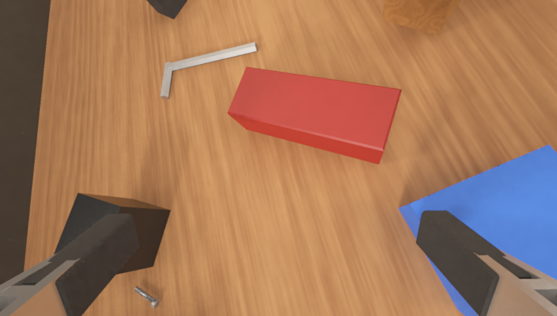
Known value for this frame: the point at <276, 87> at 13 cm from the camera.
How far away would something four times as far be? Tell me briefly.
That comes to 52 cm.
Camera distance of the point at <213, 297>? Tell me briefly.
The distance from the camera to the point at <213, 297> is 13.9 cm.
